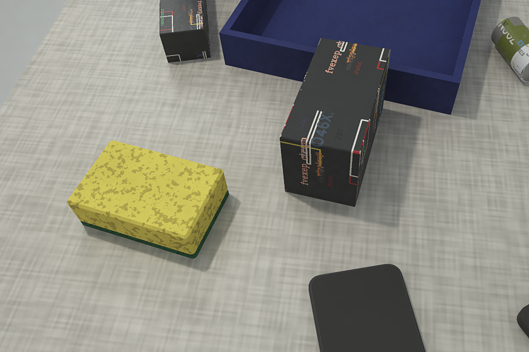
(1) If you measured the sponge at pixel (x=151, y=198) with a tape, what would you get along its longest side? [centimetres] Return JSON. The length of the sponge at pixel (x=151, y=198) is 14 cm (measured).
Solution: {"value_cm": 14}
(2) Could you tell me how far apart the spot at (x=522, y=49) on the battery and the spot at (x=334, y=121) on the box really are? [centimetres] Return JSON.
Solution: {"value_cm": 29}
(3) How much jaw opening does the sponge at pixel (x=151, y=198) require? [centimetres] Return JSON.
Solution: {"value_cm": 9.4}
